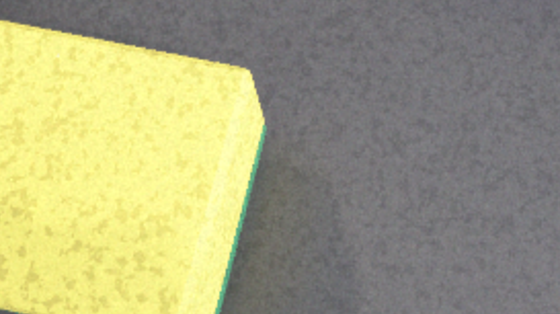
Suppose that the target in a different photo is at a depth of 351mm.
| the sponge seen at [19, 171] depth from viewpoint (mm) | 172 |
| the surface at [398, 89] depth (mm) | 211 |
